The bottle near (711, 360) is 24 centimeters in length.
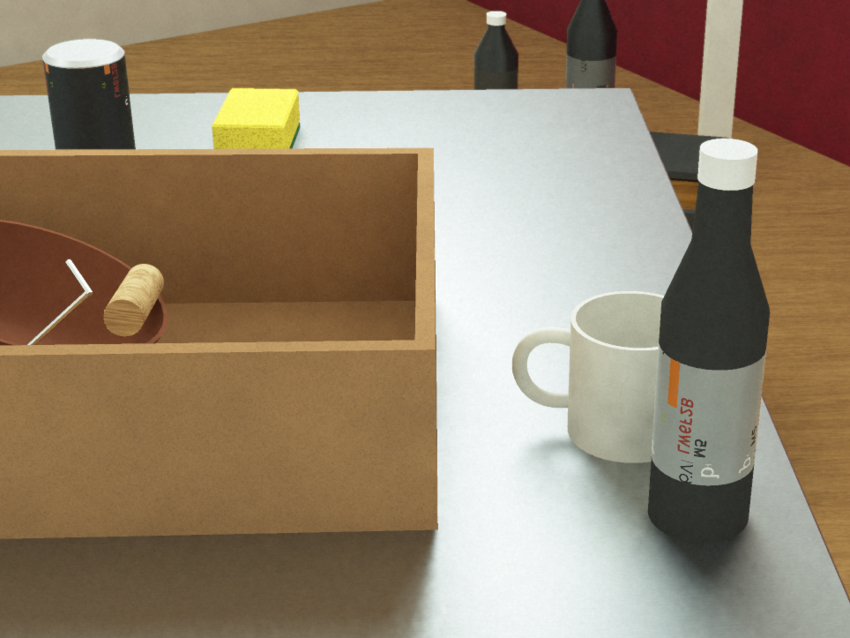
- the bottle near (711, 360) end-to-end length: 24 centimeters.
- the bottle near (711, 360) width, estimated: 6 centimeters.
